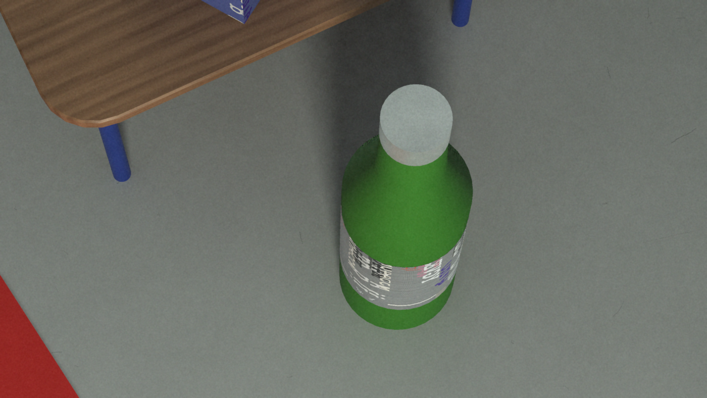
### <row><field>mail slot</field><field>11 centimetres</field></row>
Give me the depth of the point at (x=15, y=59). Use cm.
107 centimetres from the camera.

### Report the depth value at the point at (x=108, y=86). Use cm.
About 93.2 centimetres.

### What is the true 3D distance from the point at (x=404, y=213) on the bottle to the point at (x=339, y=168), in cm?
It comes to 18.5 centimetres.

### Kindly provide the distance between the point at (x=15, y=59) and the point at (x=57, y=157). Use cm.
Roughly 6.1 centimetres in a straight line.

